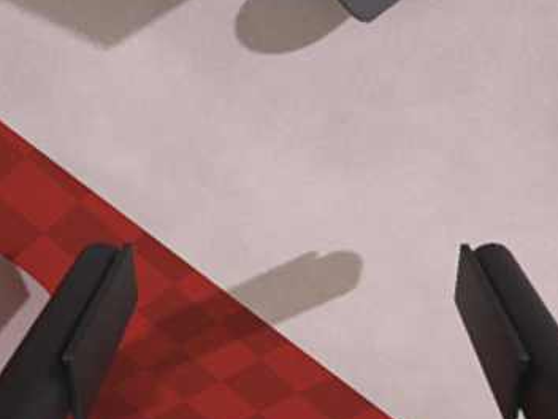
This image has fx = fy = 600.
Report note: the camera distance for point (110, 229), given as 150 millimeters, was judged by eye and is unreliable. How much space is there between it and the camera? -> roughly 190 millimeters
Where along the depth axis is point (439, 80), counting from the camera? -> roughly 142 millimeters
